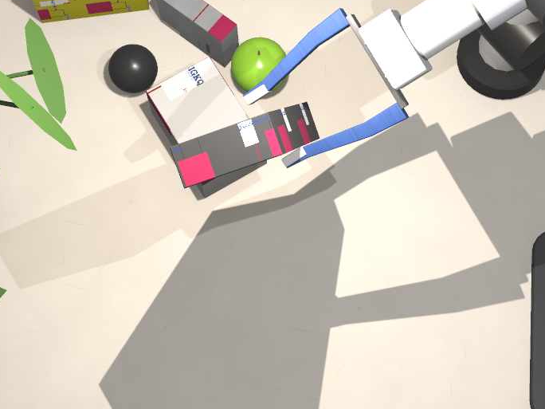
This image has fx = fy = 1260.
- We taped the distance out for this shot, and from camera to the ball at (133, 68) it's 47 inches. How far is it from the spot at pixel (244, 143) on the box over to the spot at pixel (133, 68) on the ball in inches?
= 13
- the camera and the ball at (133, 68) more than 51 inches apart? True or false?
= False.
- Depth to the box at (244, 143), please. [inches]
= 35
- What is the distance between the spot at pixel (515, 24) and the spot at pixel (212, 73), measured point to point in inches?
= 11
